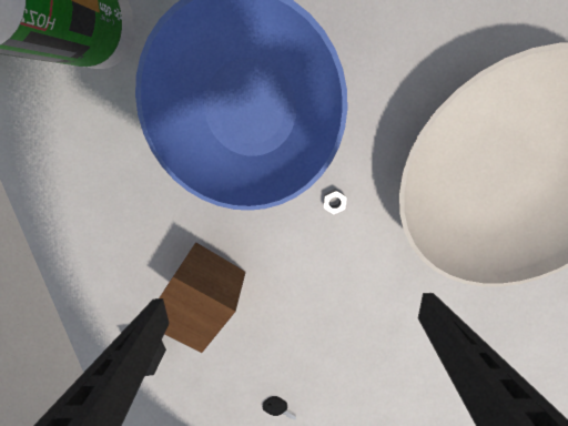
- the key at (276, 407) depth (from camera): 31.9 cm
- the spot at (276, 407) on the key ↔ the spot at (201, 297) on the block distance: 20.3 cm
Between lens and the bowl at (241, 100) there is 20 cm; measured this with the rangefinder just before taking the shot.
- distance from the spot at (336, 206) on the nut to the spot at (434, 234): 8 cm
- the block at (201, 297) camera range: 20.6 cm
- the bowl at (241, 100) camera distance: 20 cm
